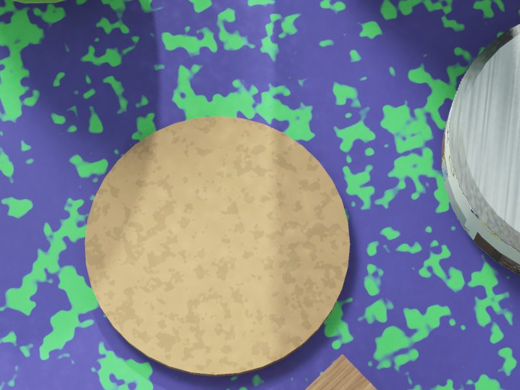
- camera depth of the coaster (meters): 0.609
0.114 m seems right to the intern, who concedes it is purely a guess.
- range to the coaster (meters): 0.609
